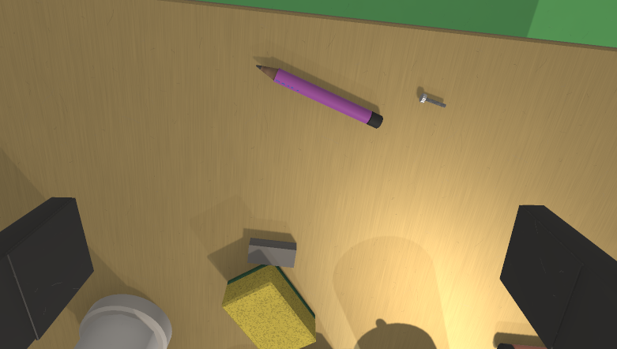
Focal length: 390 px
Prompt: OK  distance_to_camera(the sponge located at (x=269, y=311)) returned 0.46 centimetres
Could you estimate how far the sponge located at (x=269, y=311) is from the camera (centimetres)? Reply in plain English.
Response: Roughly 36.4 centimetres. The 0.46 centimetres figure must have the wrong number or unit.

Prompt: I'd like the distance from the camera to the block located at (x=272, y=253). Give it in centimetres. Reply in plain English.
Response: Around 36.7 centimetres.

